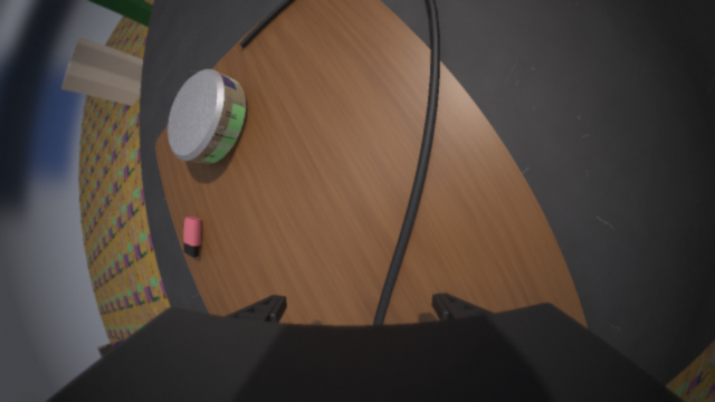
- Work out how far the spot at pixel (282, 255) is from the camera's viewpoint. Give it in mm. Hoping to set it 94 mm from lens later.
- 193 mm
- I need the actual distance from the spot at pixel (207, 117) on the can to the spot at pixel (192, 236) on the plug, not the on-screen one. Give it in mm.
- 113 mm
